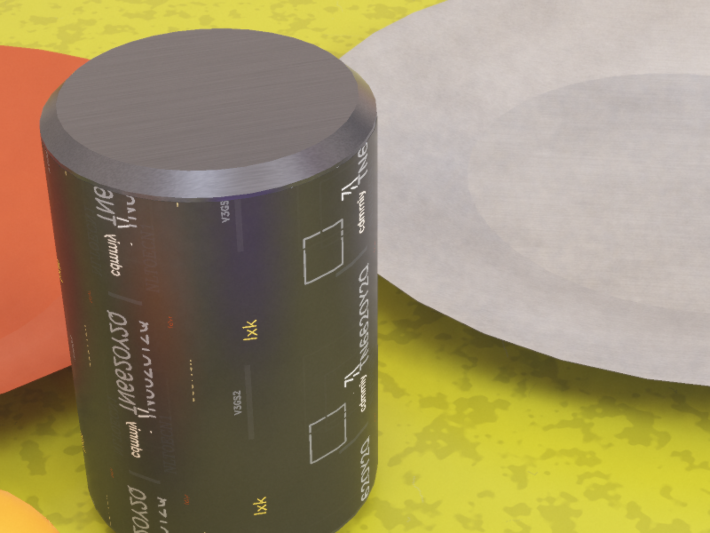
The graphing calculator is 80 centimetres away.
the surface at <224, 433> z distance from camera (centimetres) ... 36
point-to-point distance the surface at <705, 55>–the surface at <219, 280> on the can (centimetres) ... 31
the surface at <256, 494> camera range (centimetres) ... 37
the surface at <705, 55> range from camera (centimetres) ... 59
